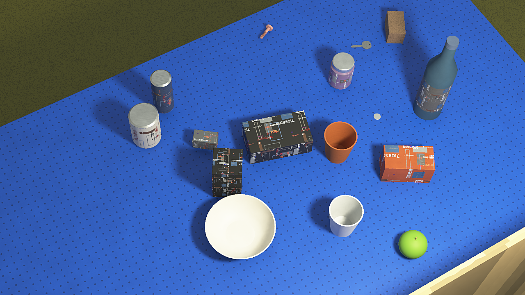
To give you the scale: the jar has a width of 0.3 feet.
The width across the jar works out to 0.3 feet.
